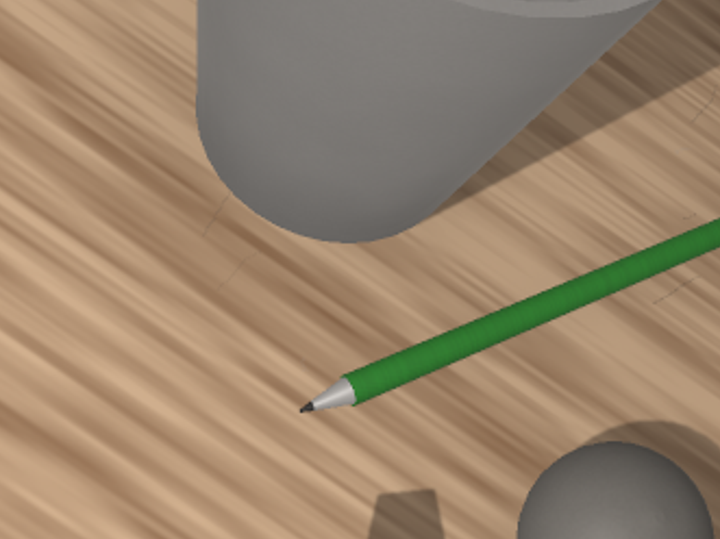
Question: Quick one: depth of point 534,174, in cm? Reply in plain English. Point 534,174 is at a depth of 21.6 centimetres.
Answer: Along the camera's viewing axis, point 534,174 is 21.6 cm out.

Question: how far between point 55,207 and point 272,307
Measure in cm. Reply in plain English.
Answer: Between point 55,207 and point 272,307, the distance is 3.6 cm.

